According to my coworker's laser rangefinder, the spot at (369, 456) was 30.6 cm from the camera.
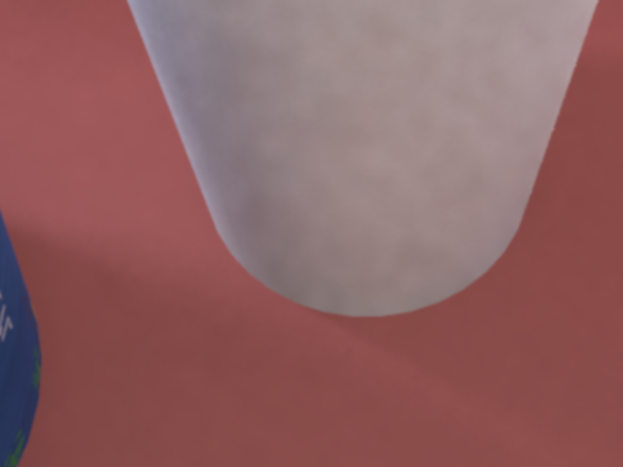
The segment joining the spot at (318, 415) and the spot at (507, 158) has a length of 5.6 cm.
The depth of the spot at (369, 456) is 30.6 cm.
